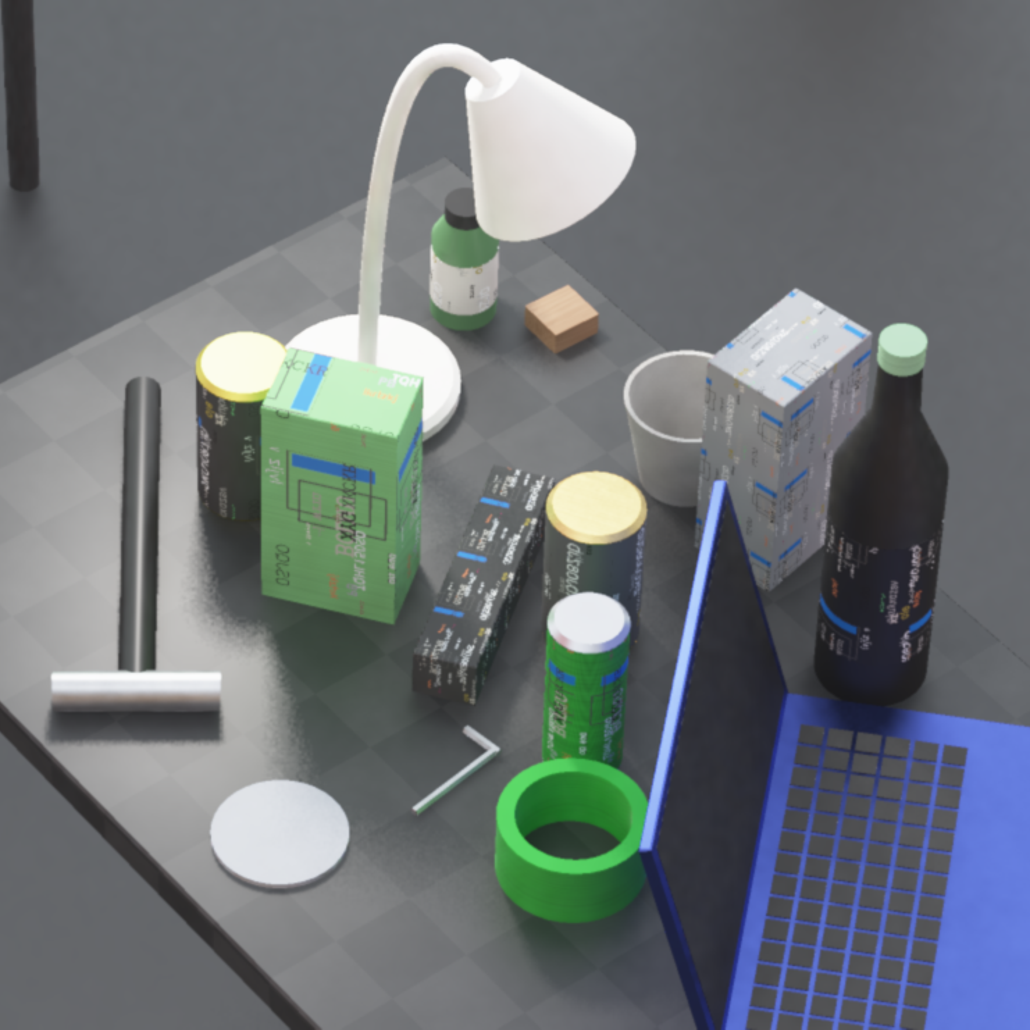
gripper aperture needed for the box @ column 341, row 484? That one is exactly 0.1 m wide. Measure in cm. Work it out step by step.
Actual size = 10.0 cm, as given
There's nothing to calculate: the width is 10.0 cm.
